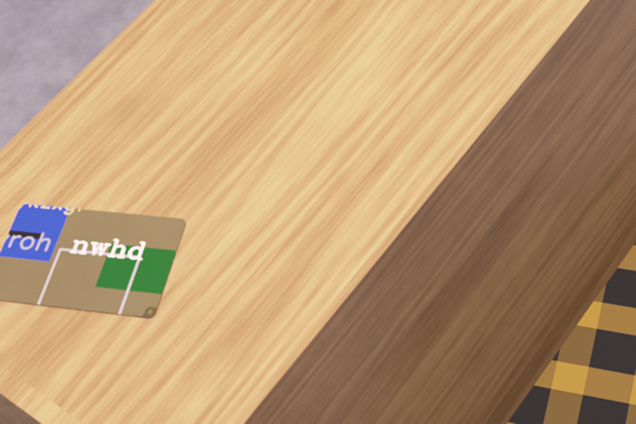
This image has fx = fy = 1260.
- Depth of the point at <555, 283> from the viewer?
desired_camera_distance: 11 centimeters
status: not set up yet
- 78.7 centimeters
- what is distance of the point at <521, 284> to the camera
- 73.4 centimeters
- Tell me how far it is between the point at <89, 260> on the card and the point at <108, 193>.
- 3.9 centimeters
